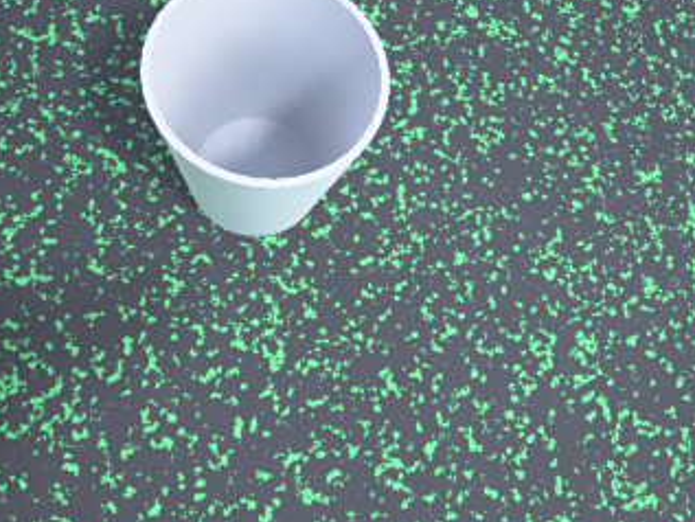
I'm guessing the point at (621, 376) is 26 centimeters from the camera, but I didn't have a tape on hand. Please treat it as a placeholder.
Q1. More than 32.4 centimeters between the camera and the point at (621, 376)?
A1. yes

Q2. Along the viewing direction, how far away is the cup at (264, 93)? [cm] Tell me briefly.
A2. The cup at (264, 93) is at a depth of 38.7 centimeters.

